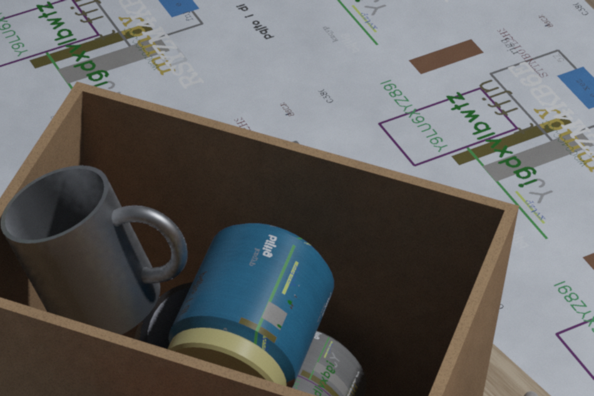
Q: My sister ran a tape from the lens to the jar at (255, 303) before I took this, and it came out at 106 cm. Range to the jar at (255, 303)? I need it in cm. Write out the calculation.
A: Distance: about 106.0 cm (as stated)
There's nothing to calculate: the depth is 106.0 cm.
